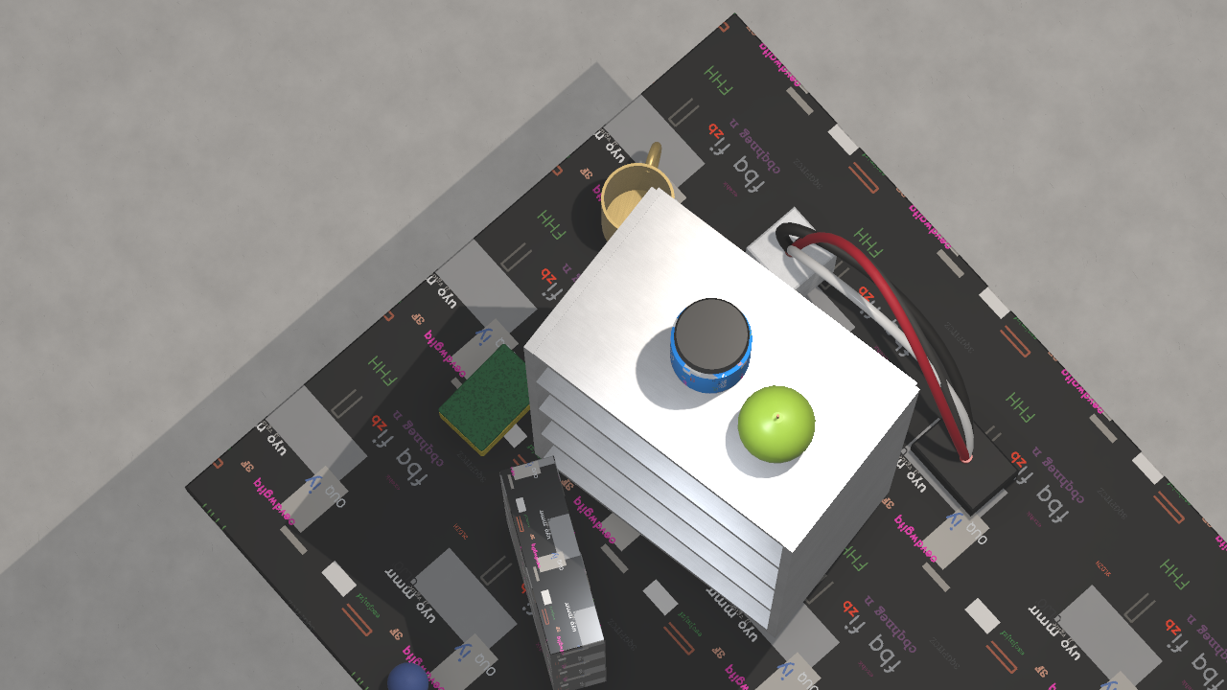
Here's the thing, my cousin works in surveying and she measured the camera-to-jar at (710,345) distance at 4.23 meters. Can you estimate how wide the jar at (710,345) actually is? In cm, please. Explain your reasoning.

Distance ~ 423.0 cm (your figure)
Edge pixels: (670, 345), (751, 345)
Span in the image = 751 - 670 = 81 px
Focal length ~ 4830 px
Physical span = distance * span in the image / focal length = 423.0 * 81 / 4830 = 7.1 cm
